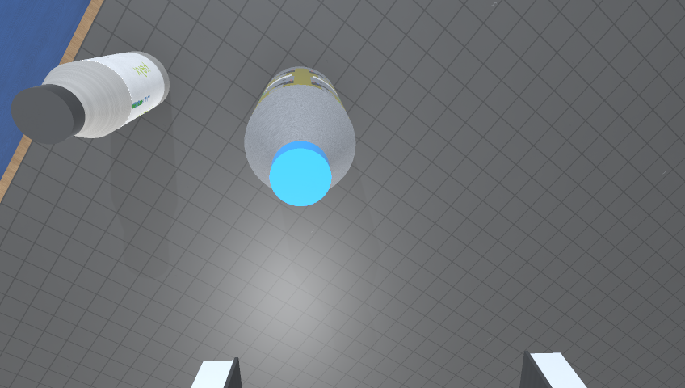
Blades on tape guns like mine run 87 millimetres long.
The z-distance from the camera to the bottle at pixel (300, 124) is 217 millimetres.
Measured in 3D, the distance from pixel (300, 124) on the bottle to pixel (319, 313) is 296 millimetres.
